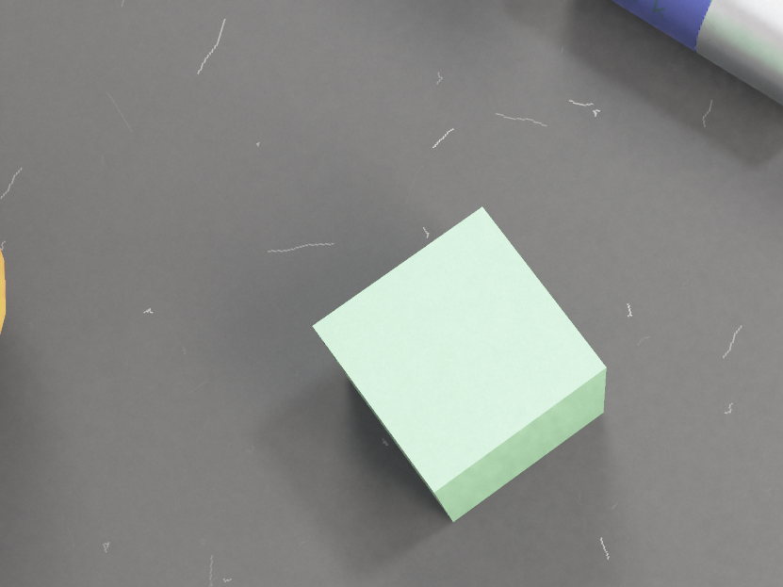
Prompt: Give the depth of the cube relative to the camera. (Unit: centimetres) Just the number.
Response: 24.8

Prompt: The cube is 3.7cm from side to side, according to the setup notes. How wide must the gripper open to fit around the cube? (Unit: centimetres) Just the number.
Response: 3.7

